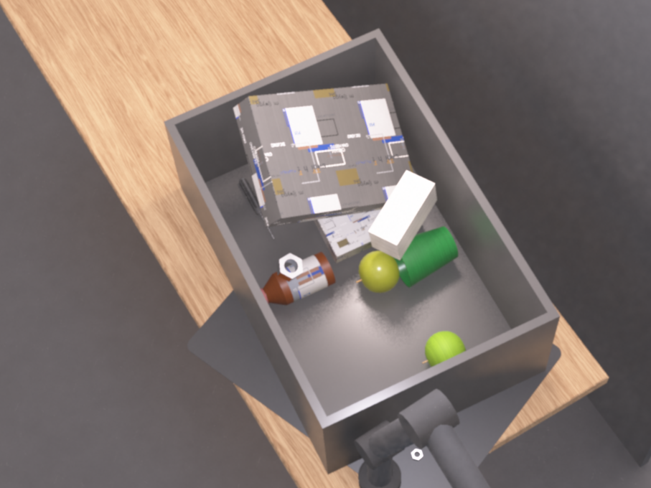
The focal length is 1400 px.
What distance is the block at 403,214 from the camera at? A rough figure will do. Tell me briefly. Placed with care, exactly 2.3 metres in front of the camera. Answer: The depth is 2.3 metres.
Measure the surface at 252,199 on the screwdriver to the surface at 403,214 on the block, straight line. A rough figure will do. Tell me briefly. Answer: I get 0.3 metres.
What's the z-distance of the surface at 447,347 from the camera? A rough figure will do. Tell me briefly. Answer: That's 2.3 metres.
